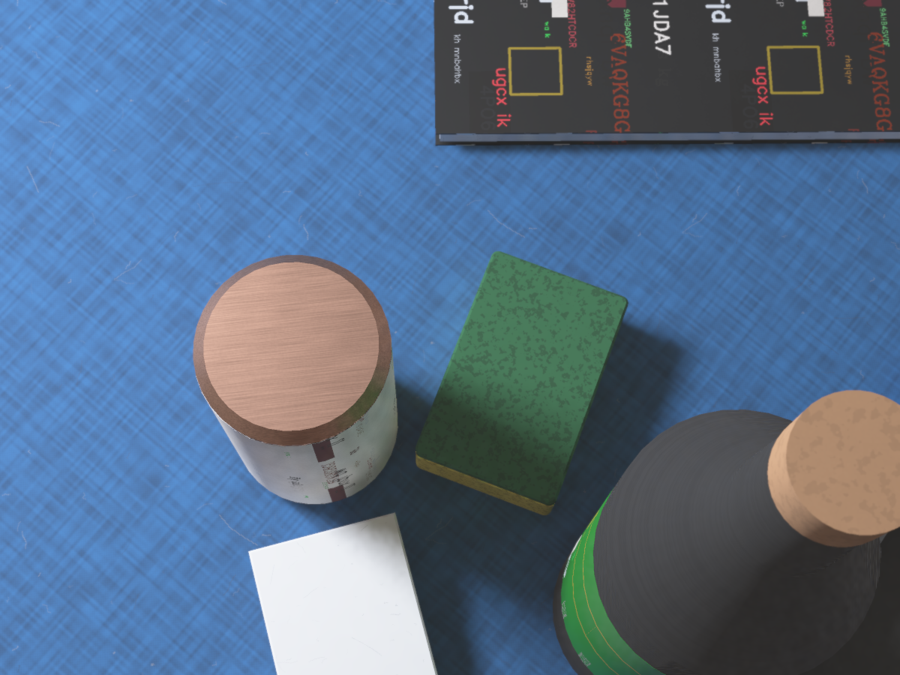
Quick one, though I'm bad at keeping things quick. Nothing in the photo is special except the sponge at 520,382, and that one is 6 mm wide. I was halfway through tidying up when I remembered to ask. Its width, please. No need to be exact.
That 6 mm doesn't fit this picture. I'd estimate 6 centimeters.
